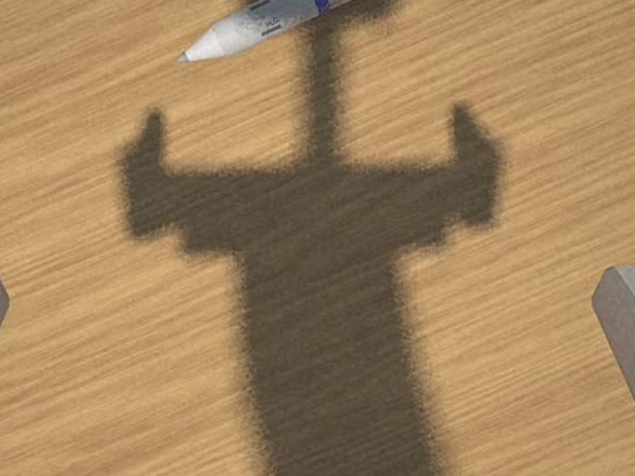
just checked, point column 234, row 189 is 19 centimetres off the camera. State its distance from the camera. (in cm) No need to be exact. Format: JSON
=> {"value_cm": 19}
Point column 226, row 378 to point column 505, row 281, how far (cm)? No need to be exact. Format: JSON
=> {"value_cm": 11}
